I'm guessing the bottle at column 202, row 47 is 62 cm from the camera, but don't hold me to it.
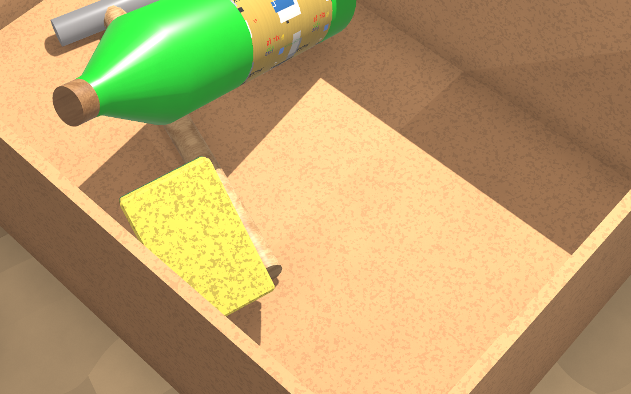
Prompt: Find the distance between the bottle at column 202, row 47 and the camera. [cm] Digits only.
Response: 72.5

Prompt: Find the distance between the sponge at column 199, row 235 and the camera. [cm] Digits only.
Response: 71.6

